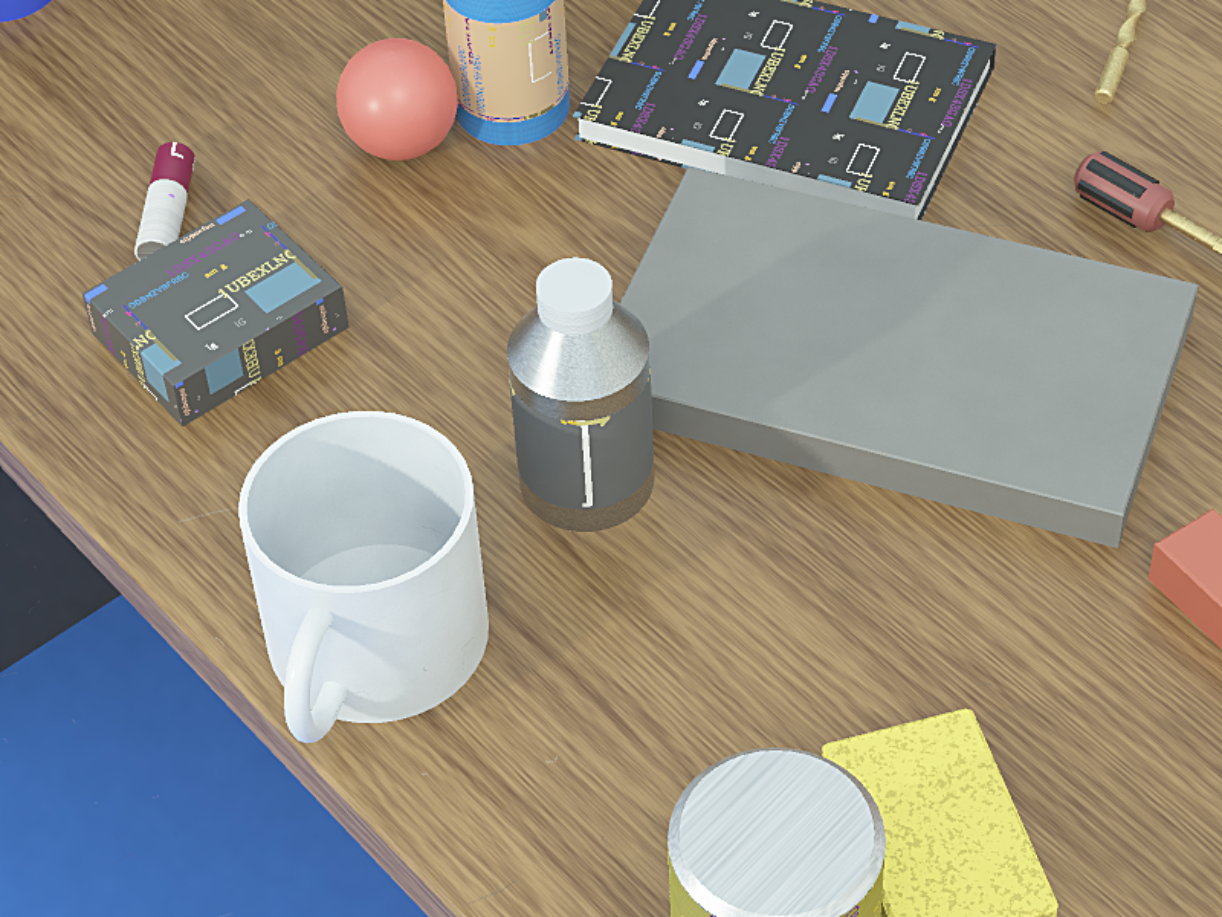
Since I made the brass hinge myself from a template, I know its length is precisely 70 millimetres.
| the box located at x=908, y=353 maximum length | 238 millimetres |
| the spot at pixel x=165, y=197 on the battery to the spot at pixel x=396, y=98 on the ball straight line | 116 millimetres |
